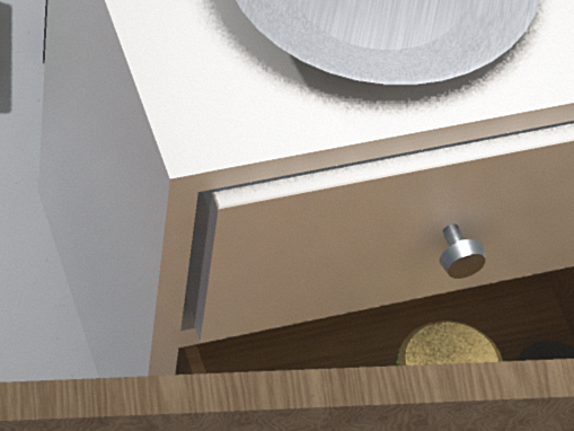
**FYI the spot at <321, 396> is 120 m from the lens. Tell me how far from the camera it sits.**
I think there's been a mix-up: it looks like 119.6cm, not 120 m.

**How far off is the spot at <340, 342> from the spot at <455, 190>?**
Around 27cm.

